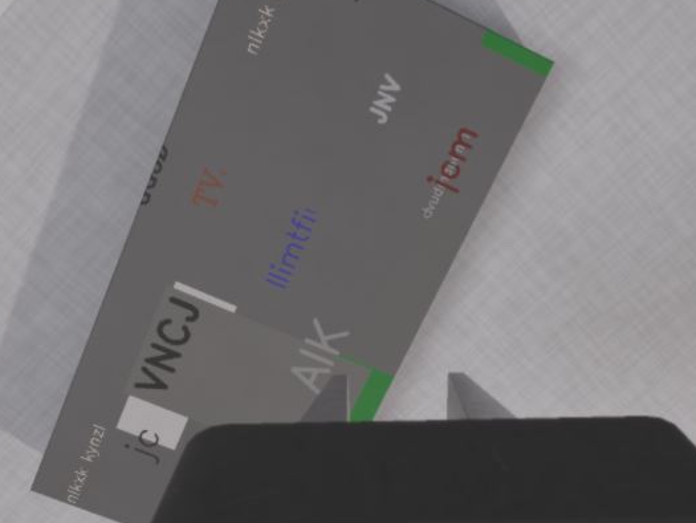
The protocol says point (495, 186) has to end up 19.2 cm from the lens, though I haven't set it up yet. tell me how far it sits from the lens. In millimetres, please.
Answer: Approximately 230 millimeters.
